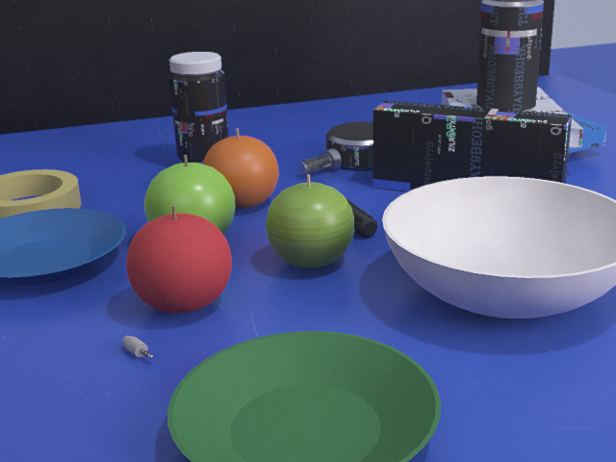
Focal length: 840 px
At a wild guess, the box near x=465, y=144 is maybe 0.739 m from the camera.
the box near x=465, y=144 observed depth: 0.827 m
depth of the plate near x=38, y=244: 0.77 m
